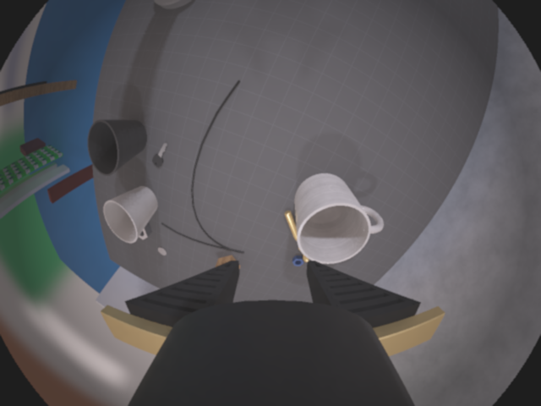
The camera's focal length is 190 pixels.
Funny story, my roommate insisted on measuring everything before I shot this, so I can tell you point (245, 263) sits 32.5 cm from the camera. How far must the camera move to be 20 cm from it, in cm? 12.5
